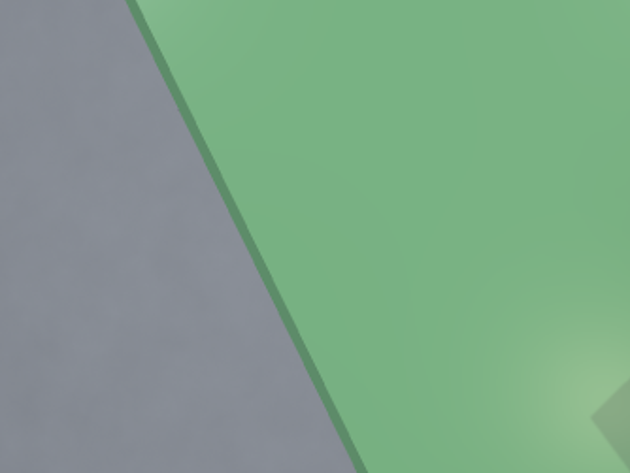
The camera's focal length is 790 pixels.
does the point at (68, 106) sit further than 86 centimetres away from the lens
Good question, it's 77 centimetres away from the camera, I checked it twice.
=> No.
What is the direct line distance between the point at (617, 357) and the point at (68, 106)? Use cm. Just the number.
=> 74
